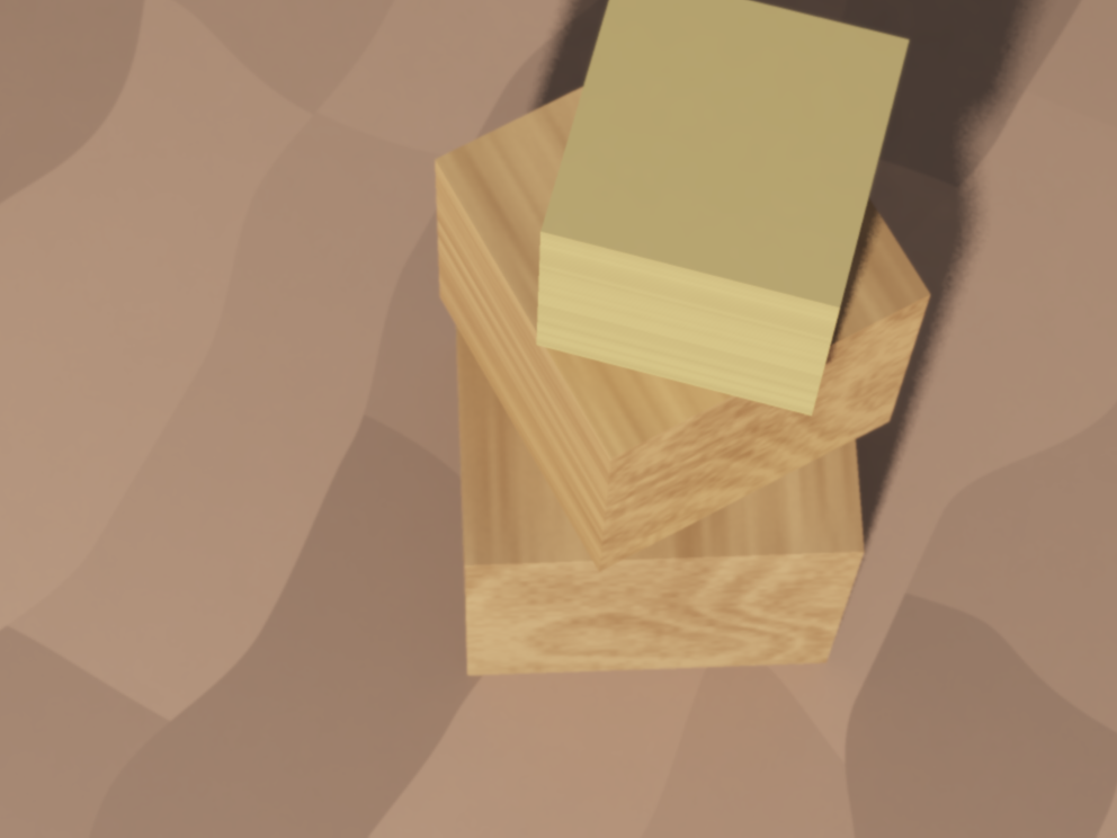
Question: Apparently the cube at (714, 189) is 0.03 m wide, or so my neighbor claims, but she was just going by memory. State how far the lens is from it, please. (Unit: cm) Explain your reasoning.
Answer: True size ≈ 2.9 cm
Edge pixels: (565, 151), (859, 227)
Size in the image = √((859 - 565)² + (227 - 151)²) = 304 px
Focal length ≈ 3330 px
Distance from the camera = focal length · true size / size in the image = 3330 · 2.9 / 304 = 31.8 cm
